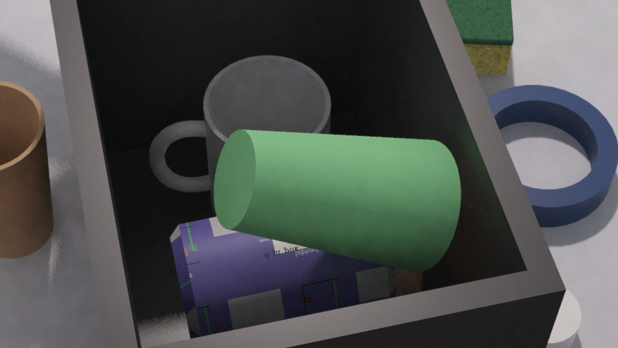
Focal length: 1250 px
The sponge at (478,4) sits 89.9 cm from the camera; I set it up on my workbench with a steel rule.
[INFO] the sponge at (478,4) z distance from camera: 89.9 cm
